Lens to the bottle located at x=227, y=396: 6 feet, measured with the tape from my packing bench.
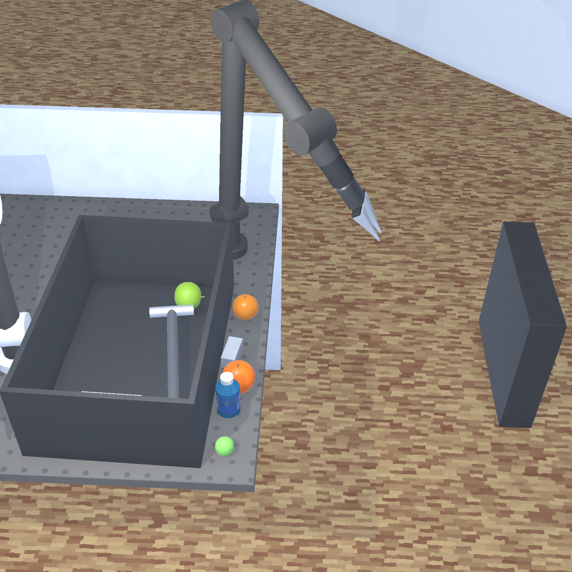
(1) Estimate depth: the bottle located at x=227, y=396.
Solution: 6 feet
